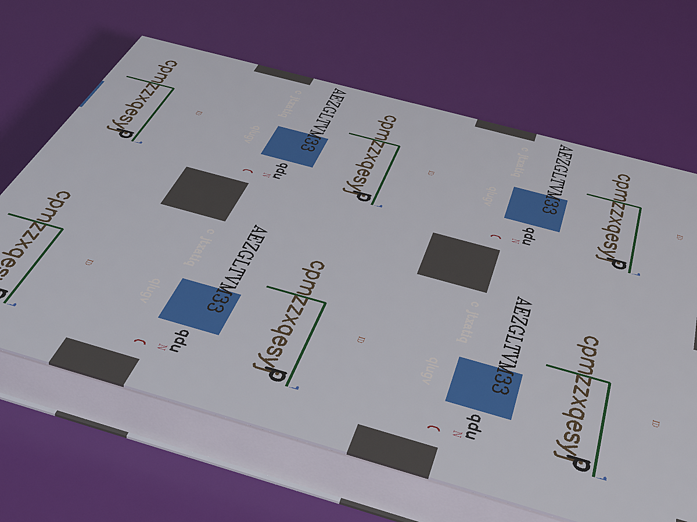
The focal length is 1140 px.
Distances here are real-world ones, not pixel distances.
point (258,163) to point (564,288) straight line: 114mm
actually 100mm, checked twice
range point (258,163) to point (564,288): 100mm
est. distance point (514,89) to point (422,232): 121mm
